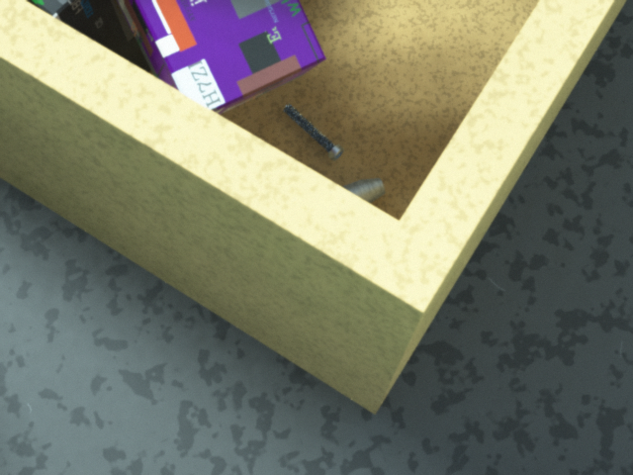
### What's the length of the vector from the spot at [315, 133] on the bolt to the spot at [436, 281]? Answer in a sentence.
The segment joining the spot at [315, 133] on the bolt and the spot at [436, 281] has a length of 0.191 m.

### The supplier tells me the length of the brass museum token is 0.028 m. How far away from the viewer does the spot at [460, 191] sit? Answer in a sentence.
The camera depth at the spot at [460, 191] is 0.171 m.

